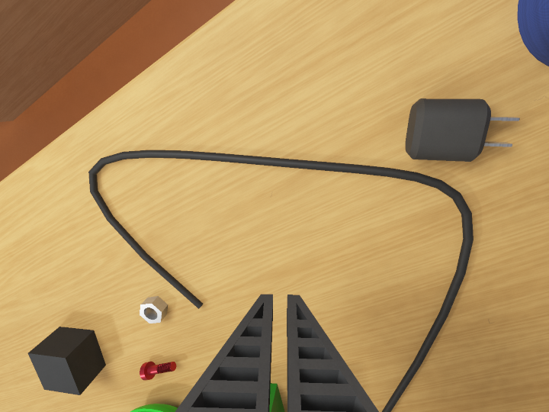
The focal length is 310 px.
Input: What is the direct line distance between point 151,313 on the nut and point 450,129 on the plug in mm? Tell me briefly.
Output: 257 millimeters or so.
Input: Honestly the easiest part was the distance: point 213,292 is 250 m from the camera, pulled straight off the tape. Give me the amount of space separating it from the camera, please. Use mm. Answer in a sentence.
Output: I think there's been a mix-up: it looks like 246 millimeters, not 250 m.
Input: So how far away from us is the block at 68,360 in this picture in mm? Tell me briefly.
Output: Somewhere near 264 millimeters.
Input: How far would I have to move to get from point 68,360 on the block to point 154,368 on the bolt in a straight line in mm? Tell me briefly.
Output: About 72 millimeters, straight-line.
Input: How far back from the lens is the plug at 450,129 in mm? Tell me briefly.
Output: 150 millimeters or so.
